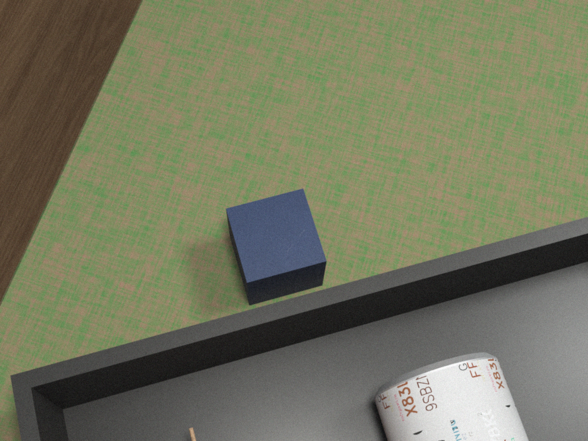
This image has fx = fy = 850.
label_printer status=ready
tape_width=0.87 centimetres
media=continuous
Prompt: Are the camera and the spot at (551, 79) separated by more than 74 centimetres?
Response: nope

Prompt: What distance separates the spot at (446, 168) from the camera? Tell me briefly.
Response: Looks like 58.2 centimetres.

